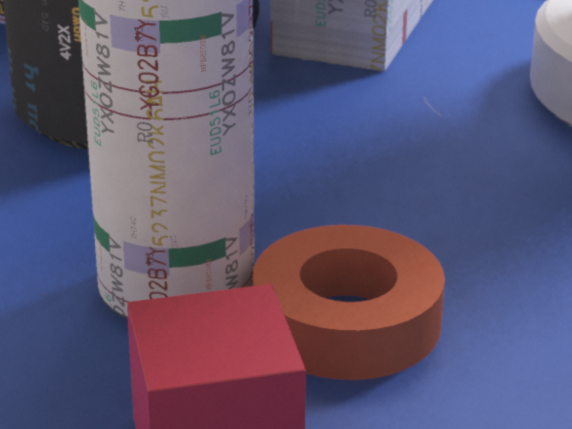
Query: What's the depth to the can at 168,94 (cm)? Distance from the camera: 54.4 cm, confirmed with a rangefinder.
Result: 54.4 cm.
